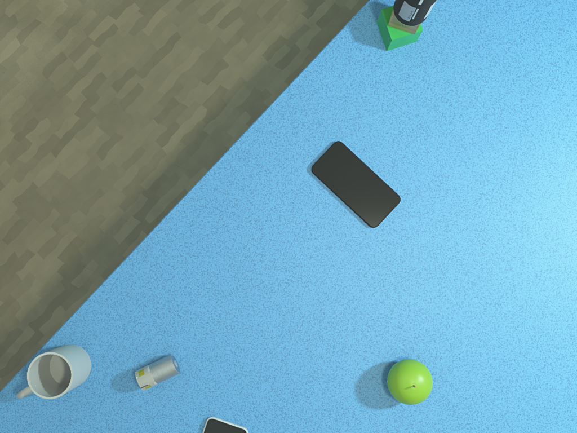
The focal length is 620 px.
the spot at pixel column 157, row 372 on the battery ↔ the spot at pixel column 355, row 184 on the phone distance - 426 millimetres.
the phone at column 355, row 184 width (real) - 68 millimetres.
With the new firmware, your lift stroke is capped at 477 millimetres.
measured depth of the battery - 956 millimetres.
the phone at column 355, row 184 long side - 141 millimetres.
